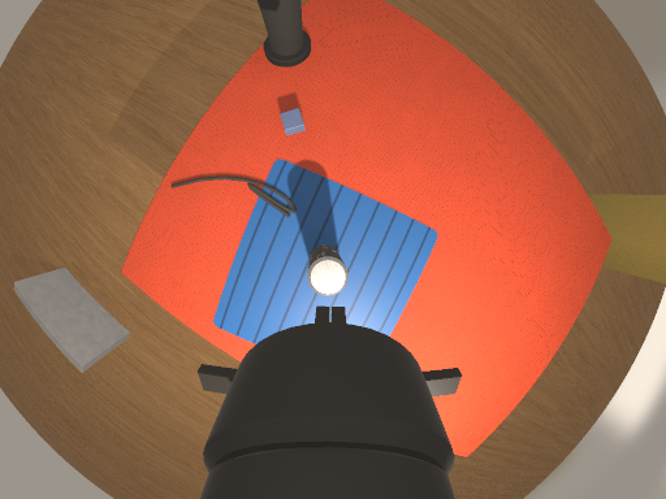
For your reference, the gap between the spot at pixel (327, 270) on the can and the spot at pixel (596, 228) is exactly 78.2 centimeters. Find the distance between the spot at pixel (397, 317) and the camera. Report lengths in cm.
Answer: Around 50.4 centimeters
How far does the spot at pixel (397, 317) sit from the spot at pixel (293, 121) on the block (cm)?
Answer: Around 40.2 centimeters
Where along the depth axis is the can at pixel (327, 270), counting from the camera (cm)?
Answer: Around 34.7 centimeters
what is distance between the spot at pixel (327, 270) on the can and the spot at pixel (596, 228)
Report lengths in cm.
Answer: 78.2 centimeters
